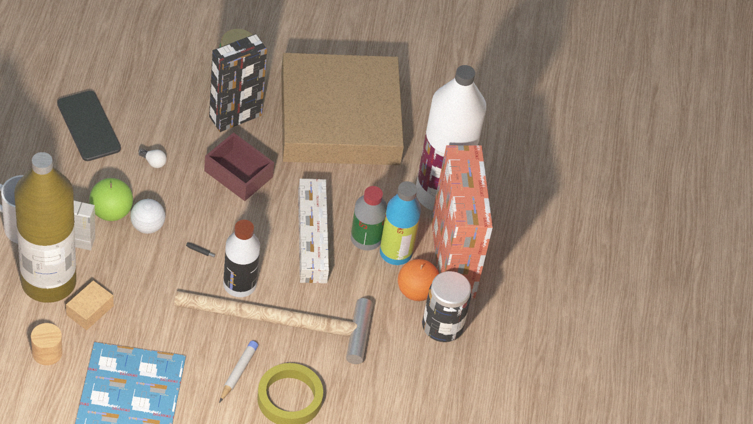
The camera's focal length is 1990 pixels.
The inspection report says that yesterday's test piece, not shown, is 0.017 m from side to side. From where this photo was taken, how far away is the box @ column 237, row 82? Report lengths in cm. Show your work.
Physical span ≈ 9.3 cm
Opposite edges: (210, 81), (264, 84)
Span in the image = √((264 − 210)² + (84 − 81)²) = 54 px
Depth = focal length × physical span / span in the image = 1990 × 9.3 / 54 = 342.7 cm
